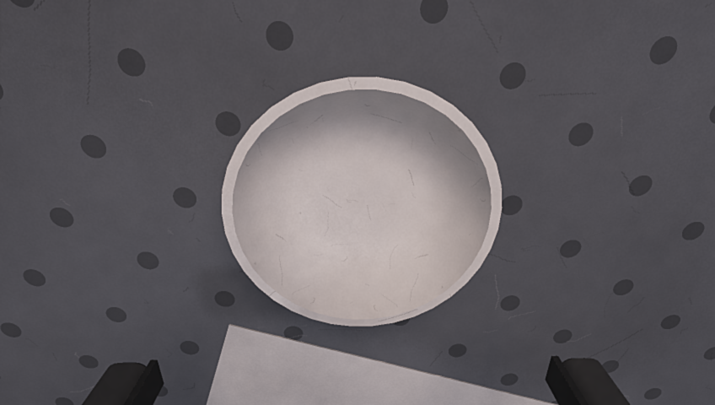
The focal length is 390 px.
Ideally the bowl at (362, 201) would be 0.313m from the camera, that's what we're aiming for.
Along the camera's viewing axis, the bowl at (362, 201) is 0.132m out.
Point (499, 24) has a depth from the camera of 0.113m.
